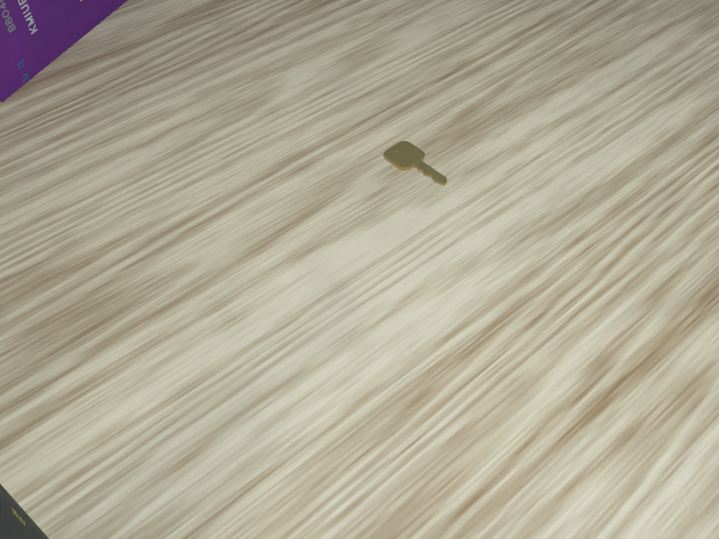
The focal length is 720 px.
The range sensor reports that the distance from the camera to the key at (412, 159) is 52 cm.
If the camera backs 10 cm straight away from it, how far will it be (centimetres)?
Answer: That would be 62 cm.
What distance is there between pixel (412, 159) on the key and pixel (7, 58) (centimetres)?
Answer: It comes to 32.4 cm.
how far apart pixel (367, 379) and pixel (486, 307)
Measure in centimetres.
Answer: It comes to 8.8 cm.
